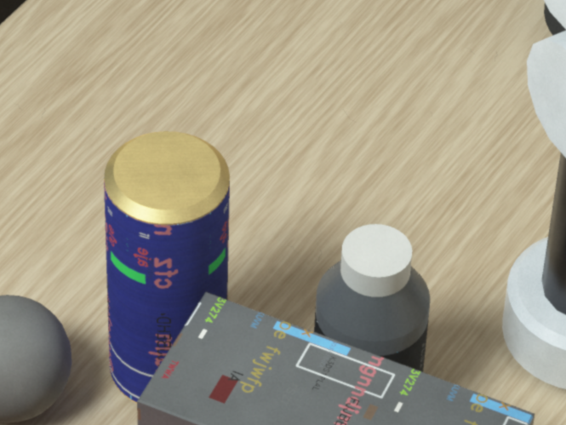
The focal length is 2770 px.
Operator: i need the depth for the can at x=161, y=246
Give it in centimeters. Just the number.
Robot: 116.2
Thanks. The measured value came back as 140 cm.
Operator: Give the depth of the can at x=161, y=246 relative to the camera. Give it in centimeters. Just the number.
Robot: 140
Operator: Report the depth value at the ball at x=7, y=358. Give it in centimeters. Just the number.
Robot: 144.9
